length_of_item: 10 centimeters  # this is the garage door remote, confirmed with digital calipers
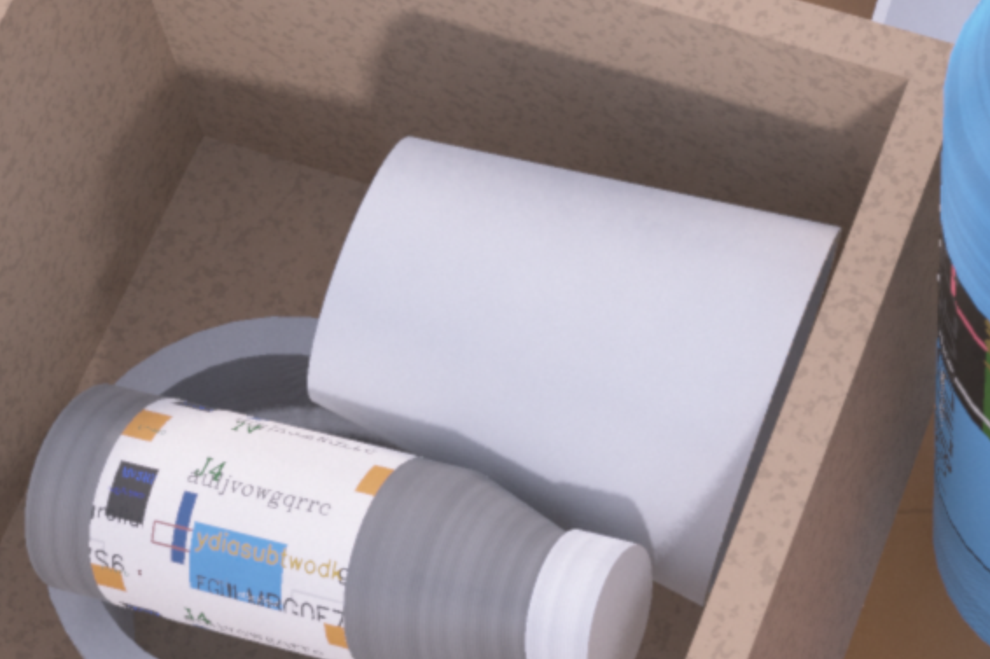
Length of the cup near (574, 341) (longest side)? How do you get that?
Depth ~ 62.1 cm
Edges: (343, 252), (777, 419)
Size in the image = sqrt((777 - 343)**2 + (419 - 252)**2) = 465 px
Focal length ~ 3180 px
Real size = depth * size in the image / focal length = 62.1 * 465 / 3180 = 9.1 cm
